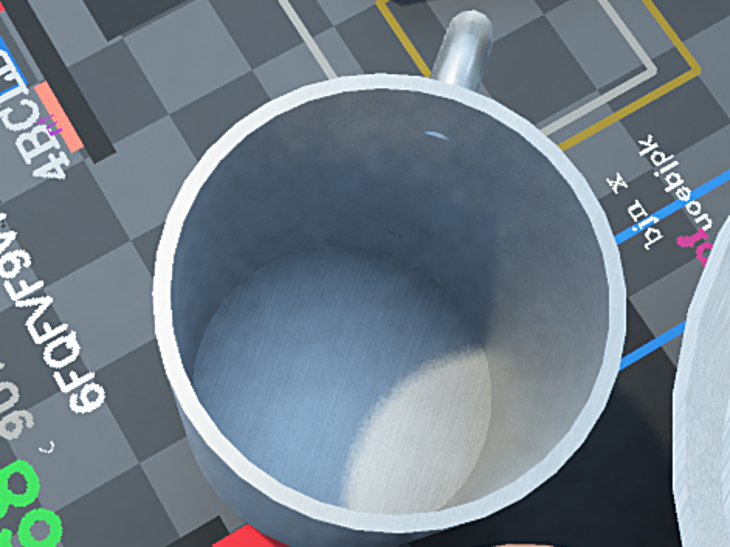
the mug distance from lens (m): 0.327
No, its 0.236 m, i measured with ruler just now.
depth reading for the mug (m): 0.236
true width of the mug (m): 0.061
